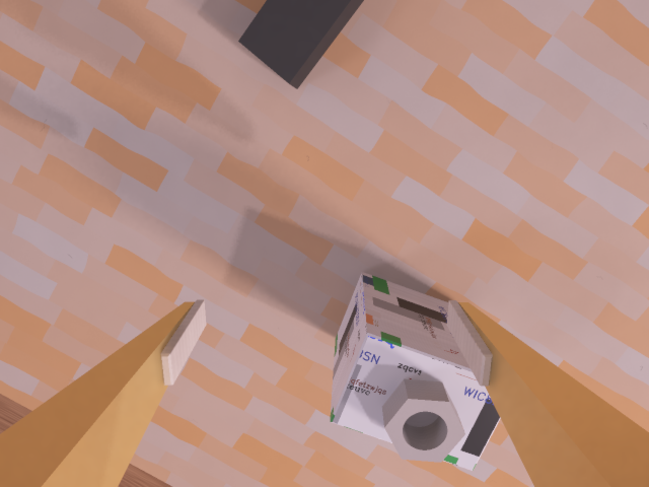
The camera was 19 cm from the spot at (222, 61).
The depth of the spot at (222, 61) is 19 cm.
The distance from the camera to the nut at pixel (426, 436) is 14.9 cm.
